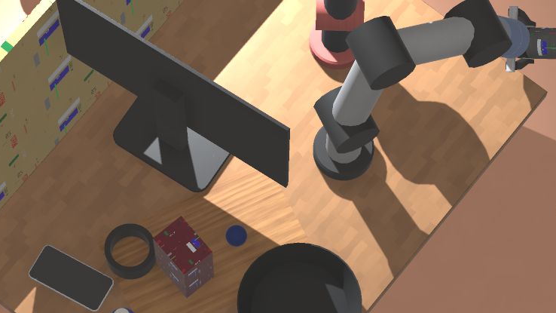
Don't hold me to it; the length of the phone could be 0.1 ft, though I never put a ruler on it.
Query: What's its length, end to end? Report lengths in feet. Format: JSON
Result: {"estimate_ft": 0.5}
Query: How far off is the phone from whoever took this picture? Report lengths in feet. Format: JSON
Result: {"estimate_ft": 14.8}
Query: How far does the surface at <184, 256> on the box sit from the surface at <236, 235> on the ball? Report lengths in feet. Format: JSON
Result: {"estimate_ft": 0.6}
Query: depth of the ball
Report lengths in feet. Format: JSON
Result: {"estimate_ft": 14.7}
